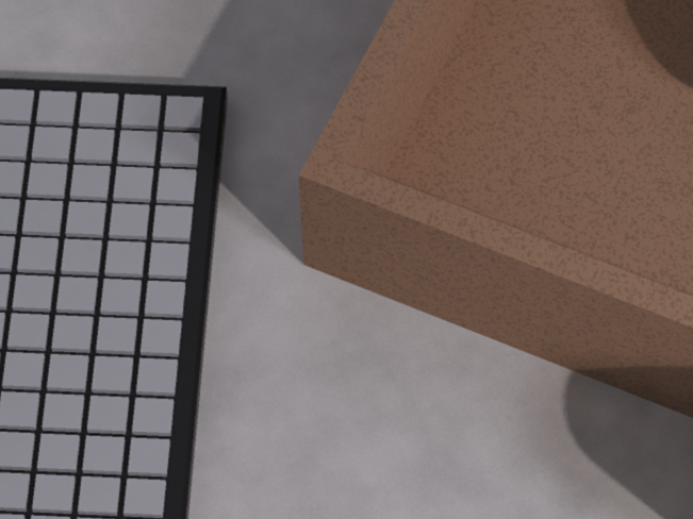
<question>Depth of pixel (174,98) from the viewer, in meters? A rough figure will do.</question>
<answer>1.4</answer>
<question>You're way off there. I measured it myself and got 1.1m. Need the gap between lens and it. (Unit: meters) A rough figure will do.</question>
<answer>1.1</answer>
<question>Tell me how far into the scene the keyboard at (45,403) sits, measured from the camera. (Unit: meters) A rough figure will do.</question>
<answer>1</answer>
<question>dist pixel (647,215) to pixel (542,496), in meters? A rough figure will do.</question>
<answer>0.1</answer>
